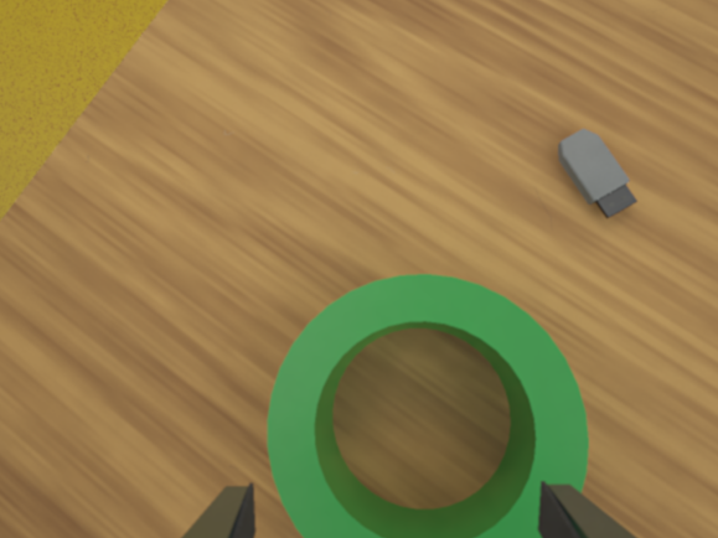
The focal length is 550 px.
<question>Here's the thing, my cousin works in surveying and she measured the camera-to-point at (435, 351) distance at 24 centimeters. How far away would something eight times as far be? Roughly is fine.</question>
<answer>192 centimeters</answer>
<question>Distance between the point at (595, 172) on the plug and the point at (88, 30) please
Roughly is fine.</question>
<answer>144 centimeters</answer>
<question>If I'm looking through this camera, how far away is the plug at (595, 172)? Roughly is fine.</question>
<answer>24 centimeters</answer>
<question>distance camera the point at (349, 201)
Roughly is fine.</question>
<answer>25 centimeters</answer>
